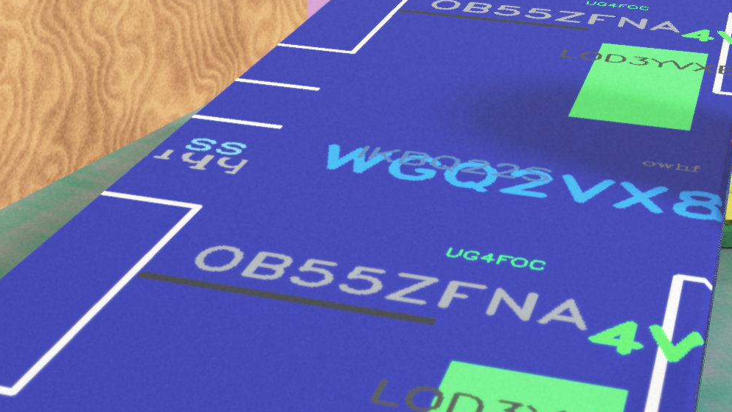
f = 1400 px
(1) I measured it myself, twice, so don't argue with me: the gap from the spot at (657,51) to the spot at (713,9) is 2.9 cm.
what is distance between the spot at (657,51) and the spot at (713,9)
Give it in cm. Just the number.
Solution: 2.9
